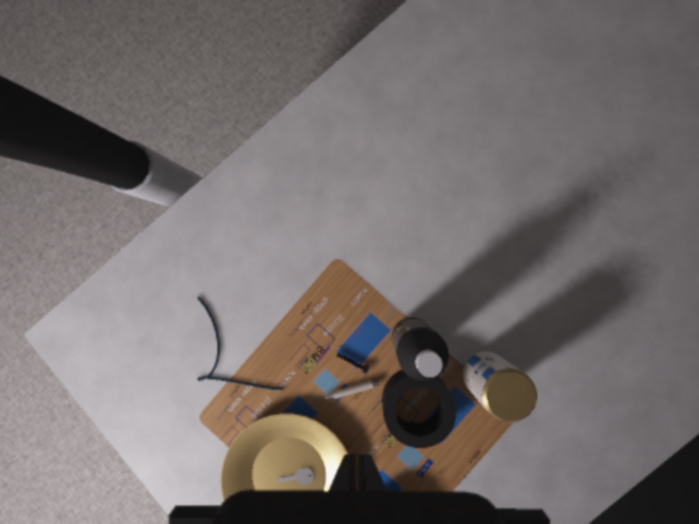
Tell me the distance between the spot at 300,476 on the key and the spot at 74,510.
Around 137.7 centimeters.

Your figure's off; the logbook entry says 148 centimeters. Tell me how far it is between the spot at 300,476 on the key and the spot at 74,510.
148 centimeters.

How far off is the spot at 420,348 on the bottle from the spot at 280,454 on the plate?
Around 35.7 centimeters.

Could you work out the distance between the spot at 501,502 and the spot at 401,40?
Around 85.3 centimeters.

